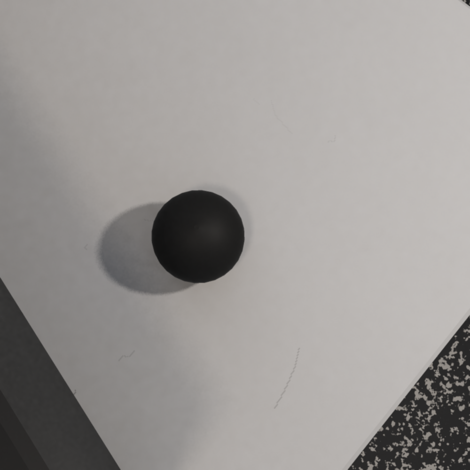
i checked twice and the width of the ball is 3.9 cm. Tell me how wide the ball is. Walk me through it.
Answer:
Physical span: about 3.9 cm, as given
Answer: 3.9 cm
